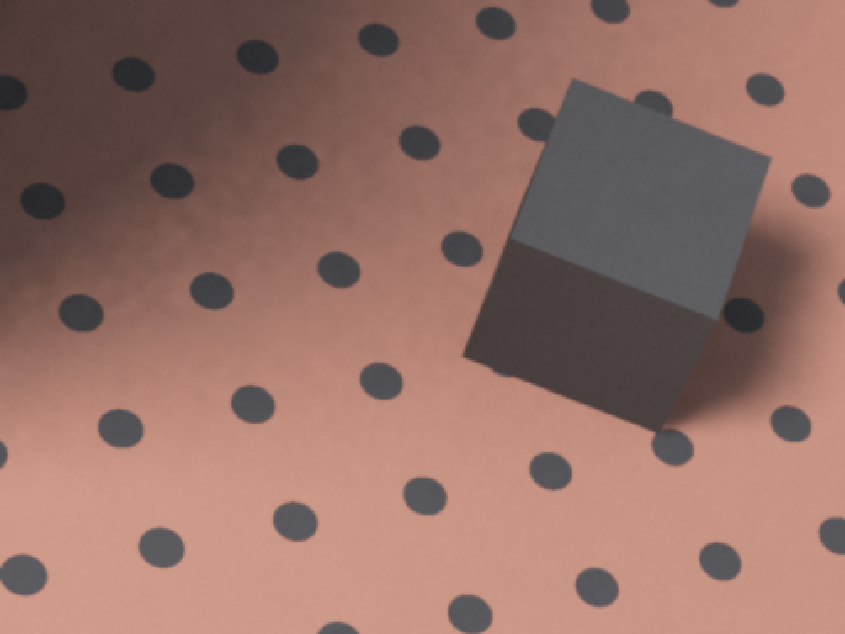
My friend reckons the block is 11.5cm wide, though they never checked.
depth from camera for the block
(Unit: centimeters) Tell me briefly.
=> The camera is separated from the block by 84cm.
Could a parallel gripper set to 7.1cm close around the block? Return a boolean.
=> True
